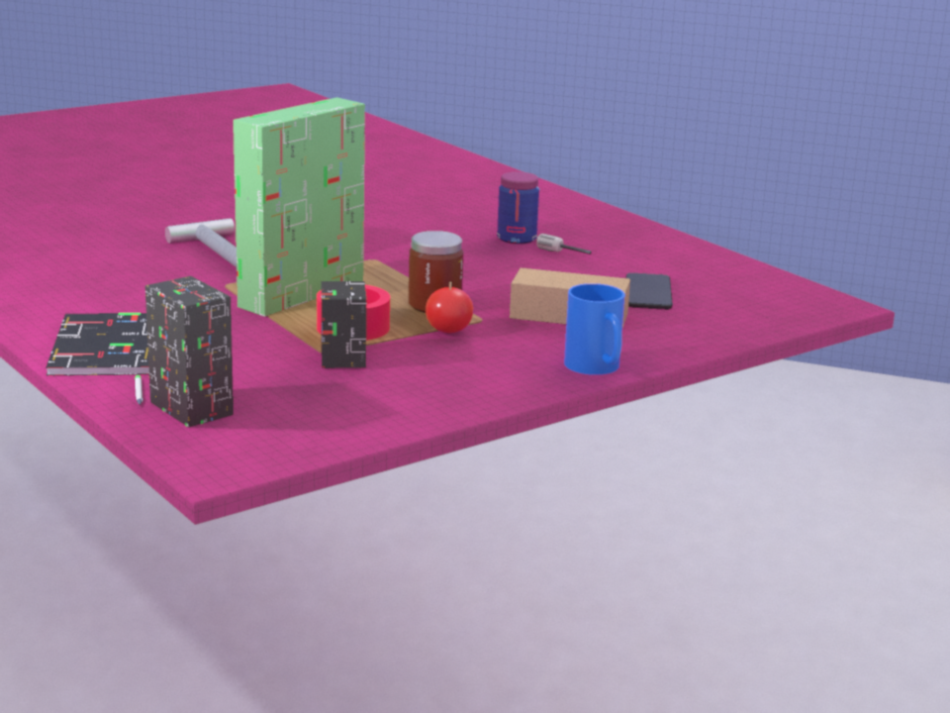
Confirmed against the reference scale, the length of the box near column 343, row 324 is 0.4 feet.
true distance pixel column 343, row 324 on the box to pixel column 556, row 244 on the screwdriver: 2.1 feet
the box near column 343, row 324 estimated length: 0.4 feet
